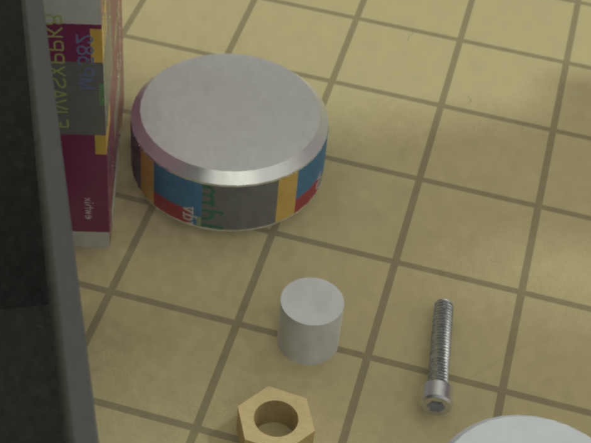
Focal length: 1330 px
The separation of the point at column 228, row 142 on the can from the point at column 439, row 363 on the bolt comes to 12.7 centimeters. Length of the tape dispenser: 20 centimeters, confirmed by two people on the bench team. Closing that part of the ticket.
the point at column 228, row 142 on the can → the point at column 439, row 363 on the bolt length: 12.7 centimeters
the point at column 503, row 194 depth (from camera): 59.4 centimeters
